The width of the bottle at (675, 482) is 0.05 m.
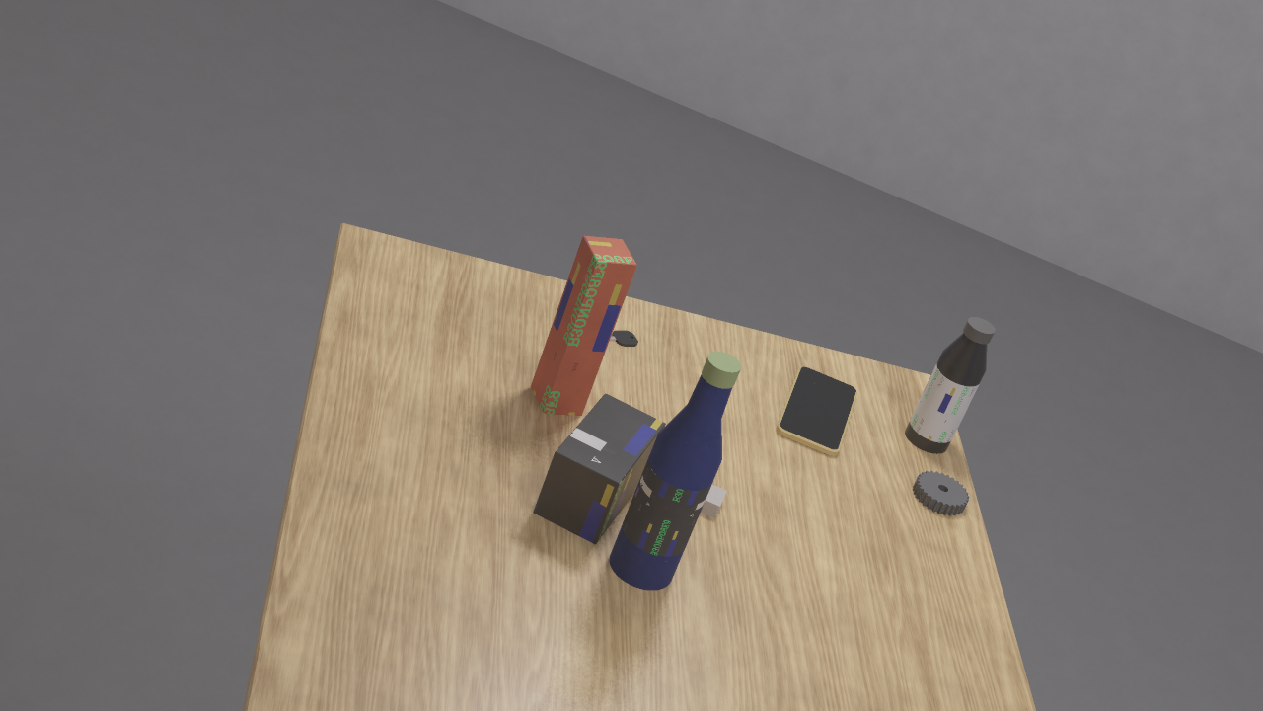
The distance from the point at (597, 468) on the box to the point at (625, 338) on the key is 0.3 m.
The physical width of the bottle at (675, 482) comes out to 0.05 m.
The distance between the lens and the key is 1.78 m.
